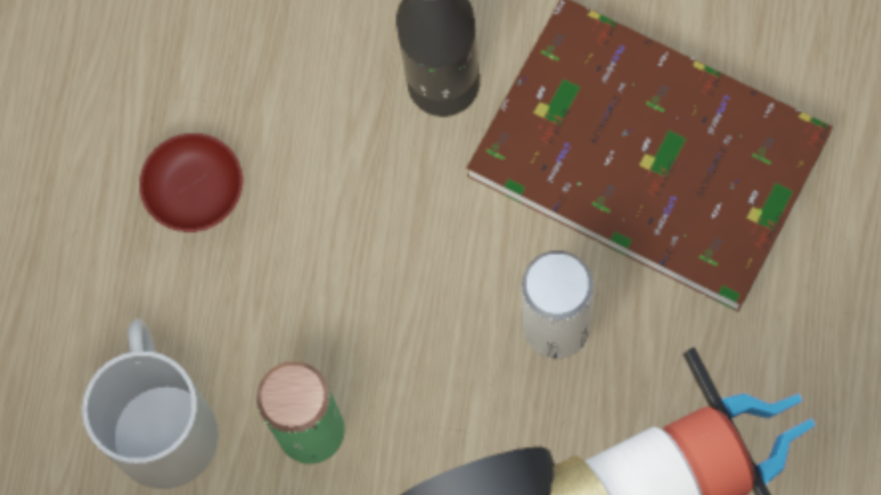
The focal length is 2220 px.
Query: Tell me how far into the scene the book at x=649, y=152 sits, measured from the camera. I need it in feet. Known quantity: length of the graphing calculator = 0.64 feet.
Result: 5.8 feet
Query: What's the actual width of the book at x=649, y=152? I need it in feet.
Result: 0.6 feet
